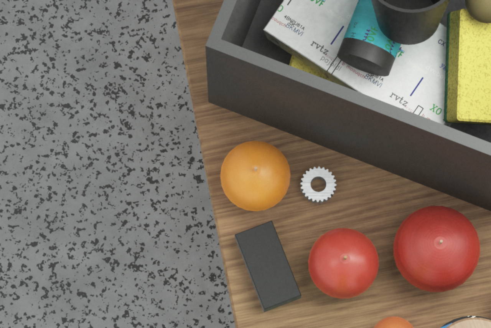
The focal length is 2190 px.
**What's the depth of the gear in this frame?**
2.02m

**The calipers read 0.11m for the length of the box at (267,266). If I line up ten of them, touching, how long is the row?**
1.1m

